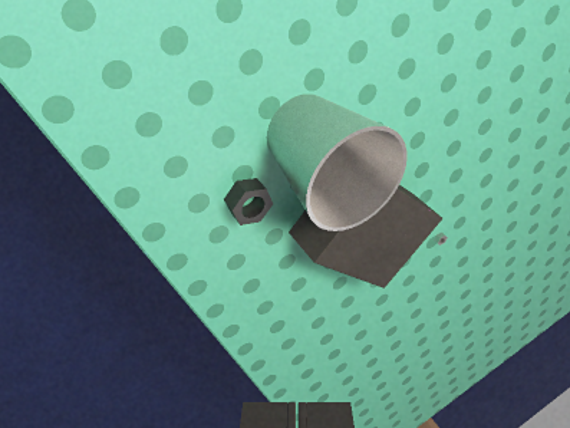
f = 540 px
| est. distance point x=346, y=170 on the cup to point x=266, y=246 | 4.3 in |
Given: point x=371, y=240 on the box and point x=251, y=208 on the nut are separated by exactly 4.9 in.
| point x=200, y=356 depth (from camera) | 72.2 in |
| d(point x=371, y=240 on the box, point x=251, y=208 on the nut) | 4.9 in |
